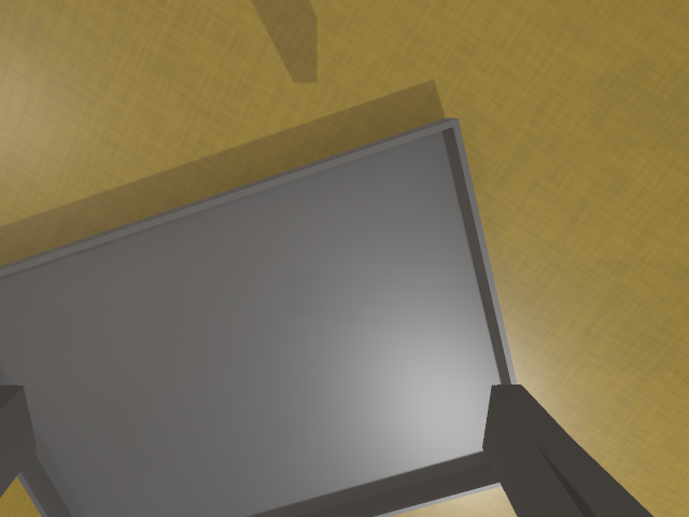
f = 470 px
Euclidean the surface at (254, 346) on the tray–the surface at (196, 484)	8 cm.
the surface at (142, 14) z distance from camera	16.9 cm.
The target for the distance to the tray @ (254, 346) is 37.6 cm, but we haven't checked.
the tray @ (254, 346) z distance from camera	20.8 cm.
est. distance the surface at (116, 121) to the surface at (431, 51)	12.4 cm.
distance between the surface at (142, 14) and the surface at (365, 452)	21 cm.
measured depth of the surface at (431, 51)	18.3 cm.
